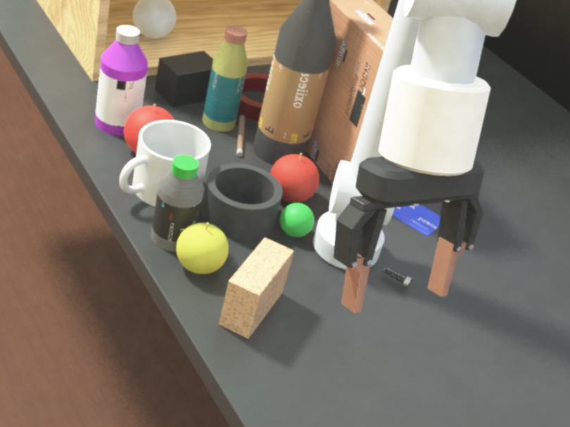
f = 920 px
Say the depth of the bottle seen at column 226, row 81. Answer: 127.4 cm
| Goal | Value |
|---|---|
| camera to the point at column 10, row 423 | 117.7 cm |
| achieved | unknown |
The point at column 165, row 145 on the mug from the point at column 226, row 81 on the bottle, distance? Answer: 14.2 cm
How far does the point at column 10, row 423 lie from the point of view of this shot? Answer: 173.6 cm
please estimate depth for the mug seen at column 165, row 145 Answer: 119.9 cm
